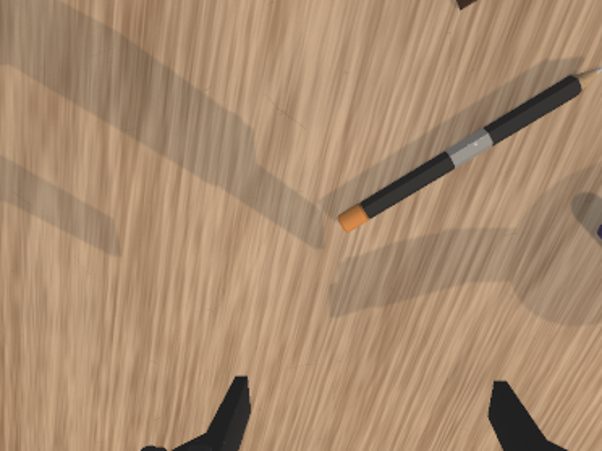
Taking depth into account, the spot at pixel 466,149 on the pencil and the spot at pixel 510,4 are 5.9 cm apart.
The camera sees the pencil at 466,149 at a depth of 16.5 cm.
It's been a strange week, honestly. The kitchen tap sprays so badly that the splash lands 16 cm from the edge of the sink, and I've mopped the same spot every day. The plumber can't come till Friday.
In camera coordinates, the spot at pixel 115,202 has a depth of 19.4 cm.
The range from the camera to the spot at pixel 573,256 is 18.2 cm.
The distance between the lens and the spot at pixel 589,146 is 16.9 cm.
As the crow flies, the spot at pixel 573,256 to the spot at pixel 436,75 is 11.4 cm.
